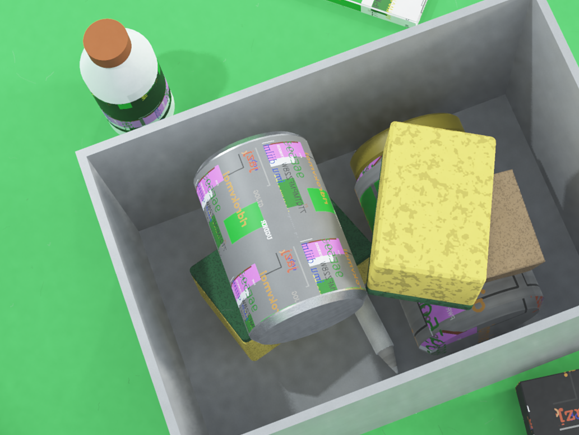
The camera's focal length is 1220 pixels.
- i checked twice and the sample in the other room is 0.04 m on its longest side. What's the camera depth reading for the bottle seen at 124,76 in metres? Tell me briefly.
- Around 0.82 m.
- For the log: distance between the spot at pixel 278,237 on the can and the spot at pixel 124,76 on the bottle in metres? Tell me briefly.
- Straight line: 0.2 m.
